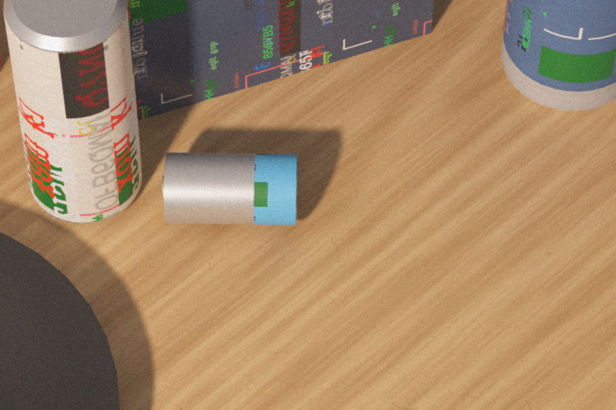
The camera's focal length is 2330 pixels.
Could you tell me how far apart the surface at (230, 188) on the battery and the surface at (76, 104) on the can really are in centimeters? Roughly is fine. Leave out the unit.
9
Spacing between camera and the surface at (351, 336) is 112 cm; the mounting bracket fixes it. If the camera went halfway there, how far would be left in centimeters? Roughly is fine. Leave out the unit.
56
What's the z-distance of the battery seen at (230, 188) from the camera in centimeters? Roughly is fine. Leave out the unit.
113
